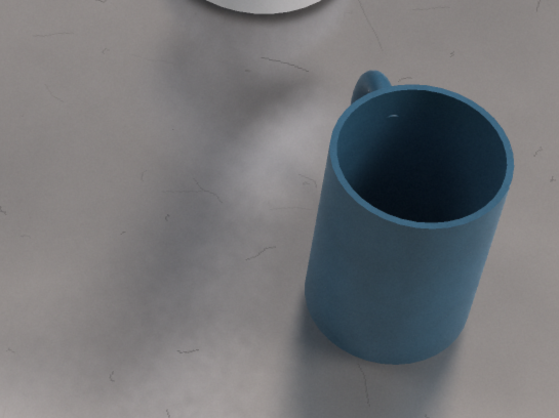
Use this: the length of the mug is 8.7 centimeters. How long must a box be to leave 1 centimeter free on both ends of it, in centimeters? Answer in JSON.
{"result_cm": 10.7}
